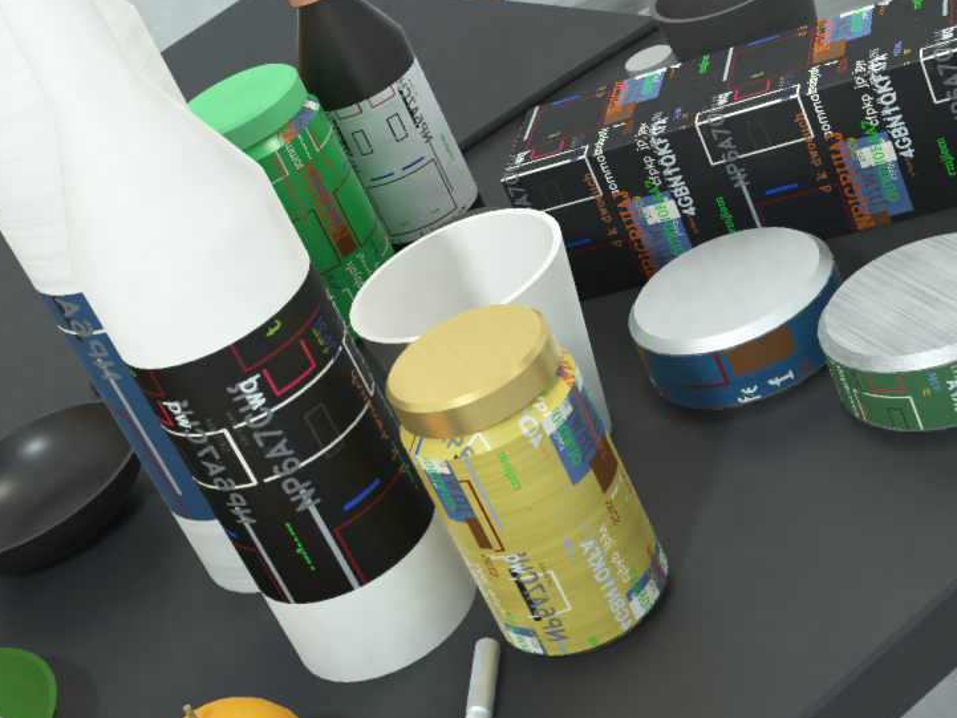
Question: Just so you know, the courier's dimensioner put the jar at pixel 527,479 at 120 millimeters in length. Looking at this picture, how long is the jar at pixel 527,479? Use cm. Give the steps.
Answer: Actual size ≈ 12.0 cm, as given
Answer: 12.0 cm
